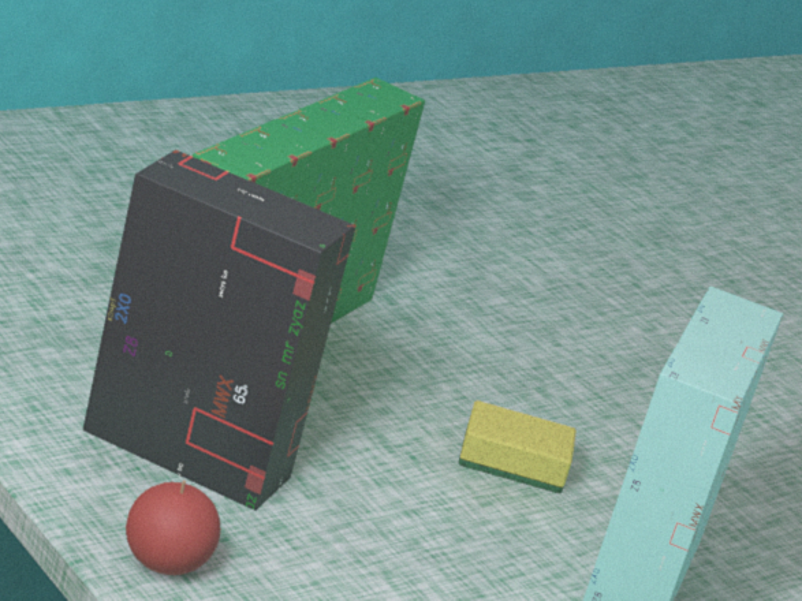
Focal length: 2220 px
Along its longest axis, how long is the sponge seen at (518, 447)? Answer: 0.09 m
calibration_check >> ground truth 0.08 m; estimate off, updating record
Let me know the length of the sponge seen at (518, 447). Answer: 0.08 m
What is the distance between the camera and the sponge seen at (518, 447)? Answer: 1.63 m
